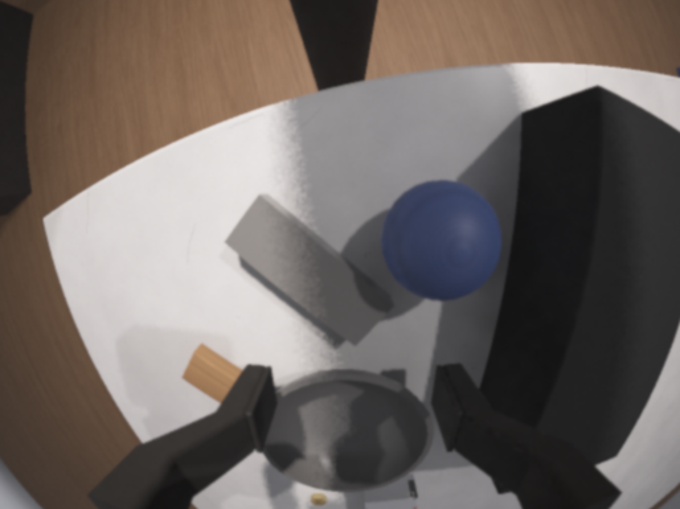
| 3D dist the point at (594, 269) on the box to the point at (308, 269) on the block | 10.1 centimeters |
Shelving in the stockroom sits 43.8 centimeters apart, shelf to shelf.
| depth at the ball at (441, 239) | 8.5 centimeters |
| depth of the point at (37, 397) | 99.2 centimeters |
